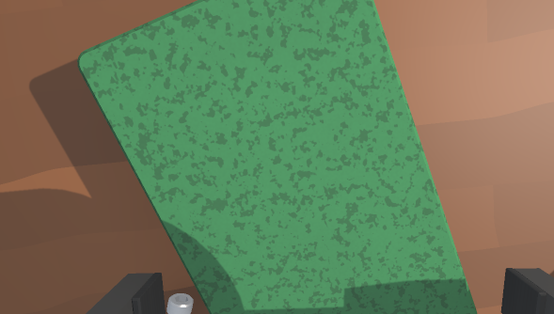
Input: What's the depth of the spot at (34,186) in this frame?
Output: 13 cm
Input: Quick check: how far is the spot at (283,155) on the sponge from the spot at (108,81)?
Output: 5 cm
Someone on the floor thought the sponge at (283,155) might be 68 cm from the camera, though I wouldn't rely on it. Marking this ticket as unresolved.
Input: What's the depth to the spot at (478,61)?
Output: 12 cm
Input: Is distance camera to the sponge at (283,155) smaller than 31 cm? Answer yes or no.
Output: Yes
